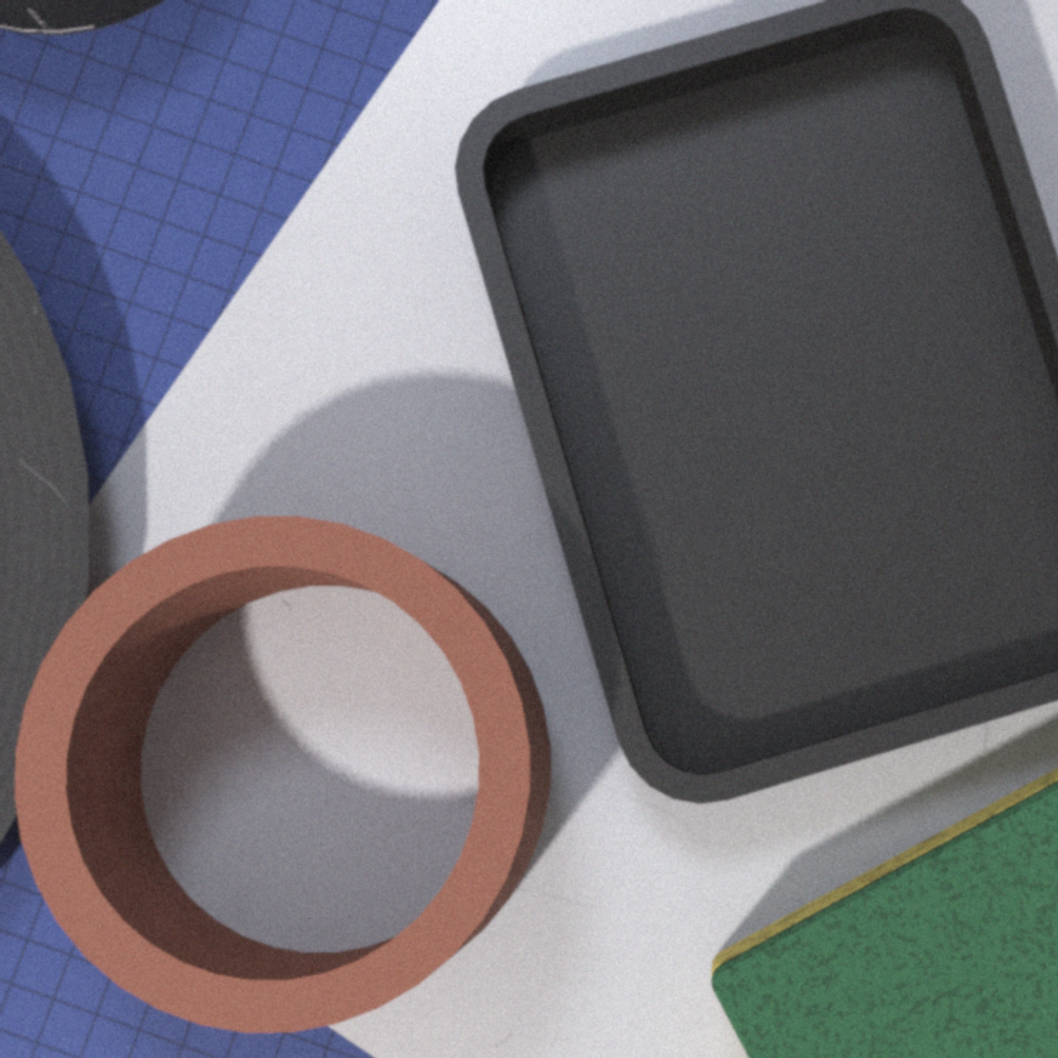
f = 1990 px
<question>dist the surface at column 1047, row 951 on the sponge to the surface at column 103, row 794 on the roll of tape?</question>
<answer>0.185 metres</answer>
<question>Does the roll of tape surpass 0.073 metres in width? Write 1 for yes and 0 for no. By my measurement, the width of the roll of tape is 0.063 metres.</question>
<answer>0</answer>
